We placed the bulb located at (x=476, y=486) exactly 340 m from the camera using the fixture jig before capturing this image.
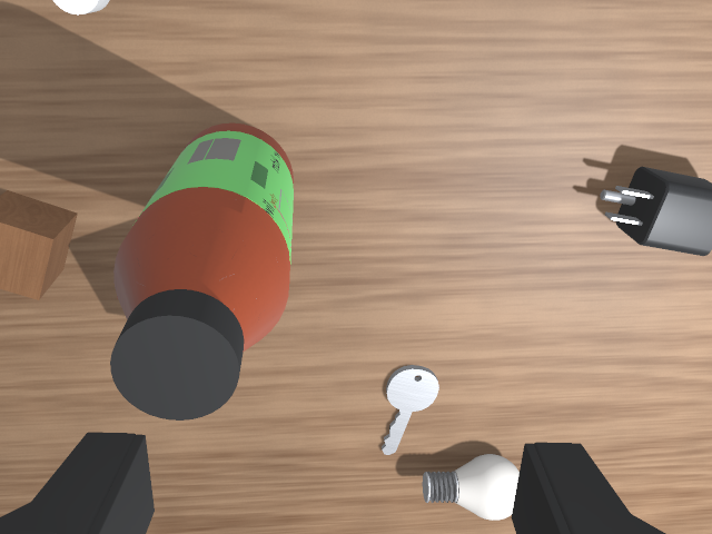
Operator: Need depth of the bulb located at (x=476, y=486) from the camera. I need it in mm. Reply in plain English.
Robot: I think there's been a mix-up: it looks like 336 mm, not 340 m.
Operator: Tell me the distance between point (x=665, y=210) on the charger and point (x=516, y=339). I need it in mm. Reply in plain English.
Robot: That's roughly 99 mm.
